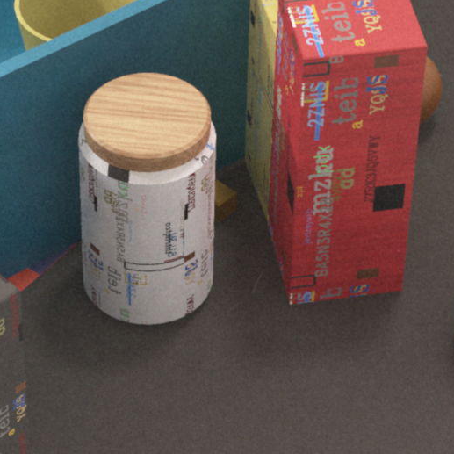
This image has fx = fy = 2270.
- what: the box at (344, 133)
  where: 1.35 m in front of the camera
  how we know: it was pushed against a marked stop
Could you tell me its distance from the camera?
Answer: 1.35 m.
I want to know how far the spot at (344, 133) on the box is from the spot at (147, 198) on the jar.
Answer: Roughly 0.12 m.
